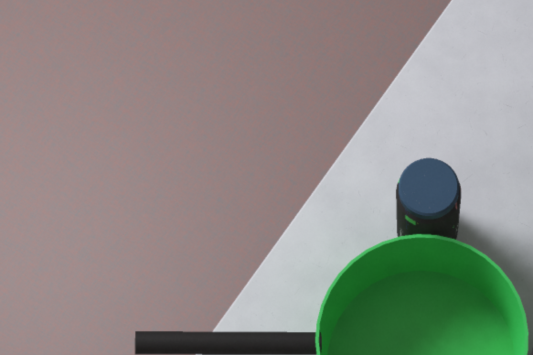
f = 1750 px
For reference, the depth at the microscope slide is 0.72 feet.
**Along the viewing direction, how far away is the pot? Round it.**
6 feet

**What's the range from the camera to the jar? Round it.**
5 feet

